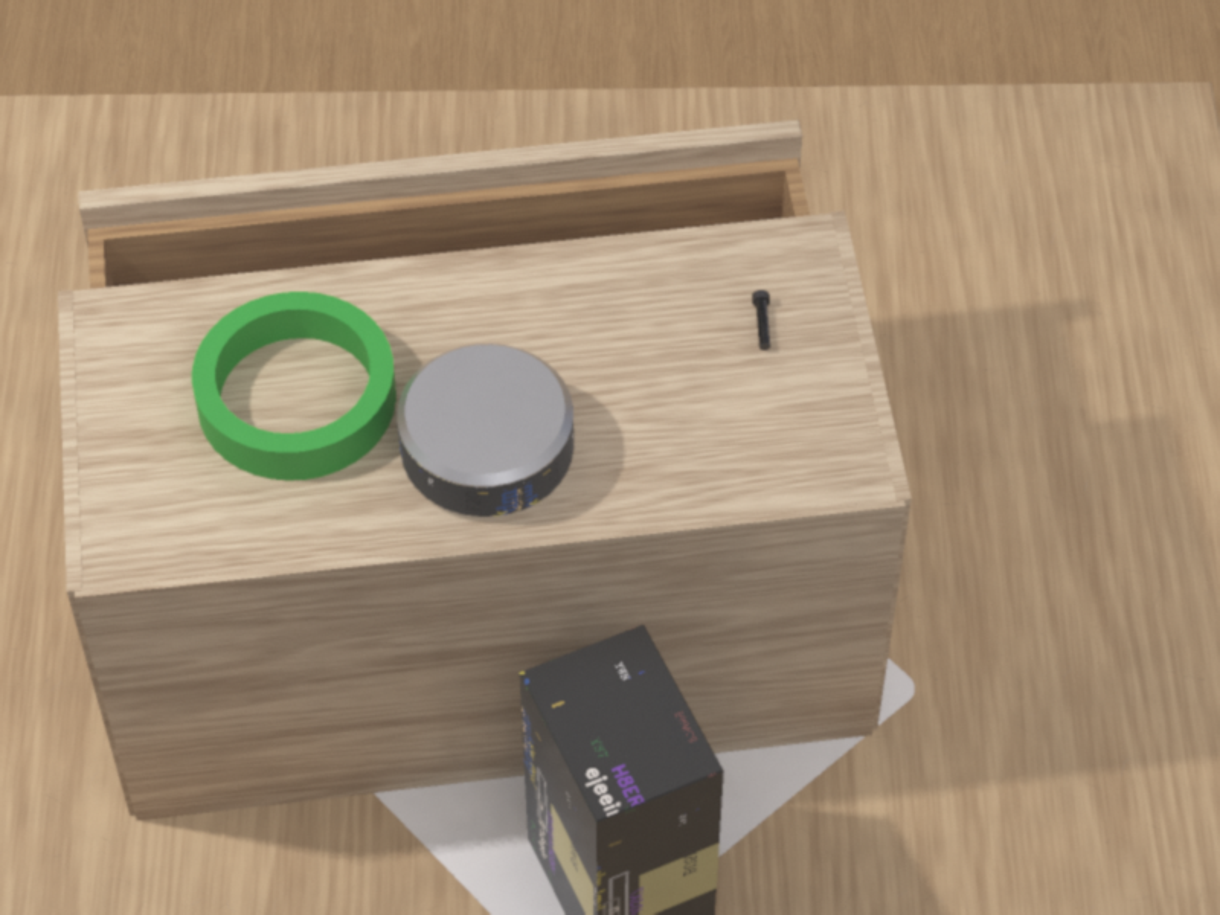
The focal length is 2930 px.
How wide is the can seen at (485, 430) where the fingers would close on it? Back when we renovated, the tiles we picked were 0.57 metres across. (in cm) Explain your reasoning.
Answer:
Depth ≈ 140.4 cm
Edges: (398, 430), (572, 430)
Size in the image = 572 − 398 = 174 px
True size = depth × size in the image ÷ focal length = 140.4 × 174 ÷ 2930 = 8.3 cm
